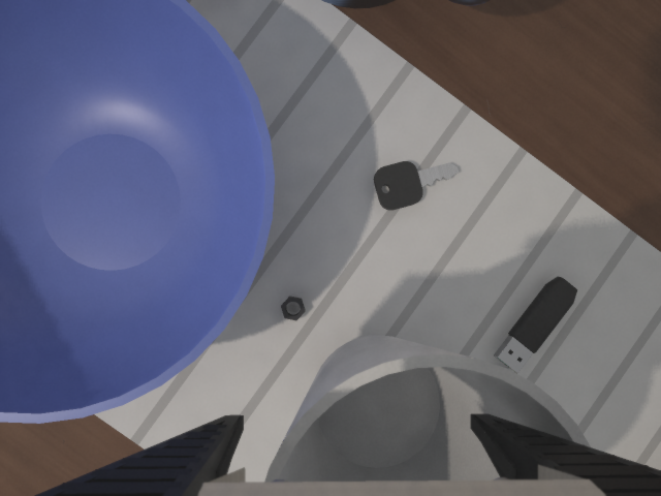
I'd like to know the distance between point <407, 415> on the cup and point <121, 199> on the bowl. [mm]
159 mm
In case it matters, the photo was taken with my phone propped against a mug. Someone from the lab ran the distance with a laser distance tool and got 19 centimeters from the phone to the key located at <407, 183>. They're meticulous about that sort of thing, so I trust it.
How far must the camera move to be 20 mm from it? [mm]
170 mm
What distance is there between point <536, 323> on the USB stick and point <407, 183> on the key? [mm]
87 mm
